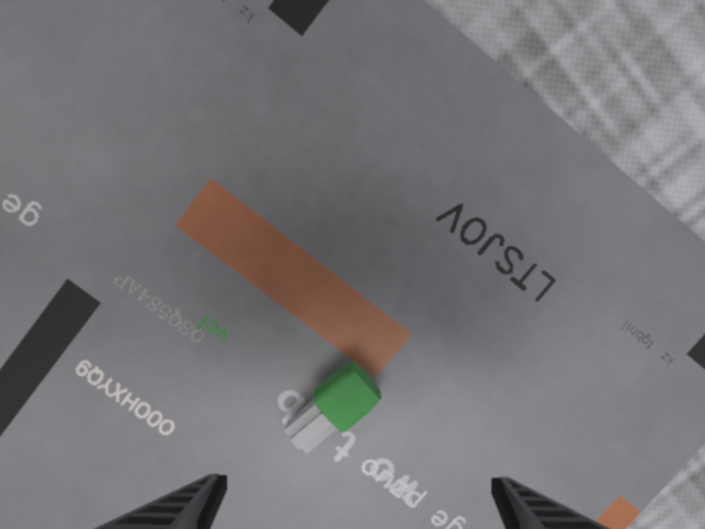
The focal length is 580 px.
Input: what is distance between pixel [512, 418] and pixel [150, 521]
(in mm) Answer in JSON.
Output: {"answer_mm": 130}
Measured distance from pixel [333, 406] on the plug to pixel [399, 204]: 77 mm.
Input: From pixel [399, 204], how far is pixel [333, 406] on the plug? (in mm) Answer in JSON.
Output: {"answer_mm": 77}
